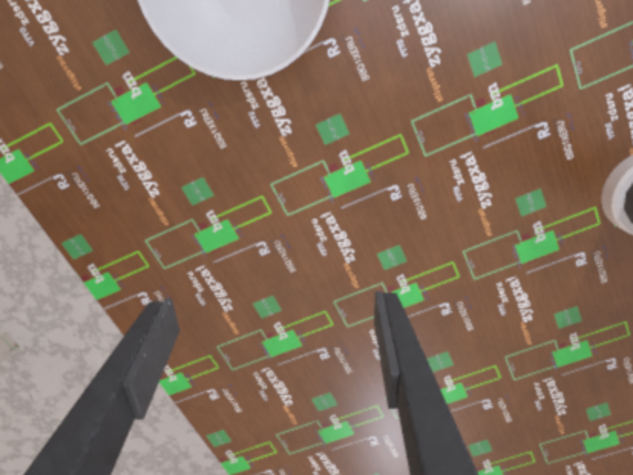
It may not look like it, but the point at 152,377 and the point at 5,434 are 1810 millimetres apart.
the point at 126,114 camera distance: 328 millimetres
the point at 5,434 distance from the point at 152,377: 1810 millimetres
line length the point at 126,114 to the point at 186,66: 65 millimetres
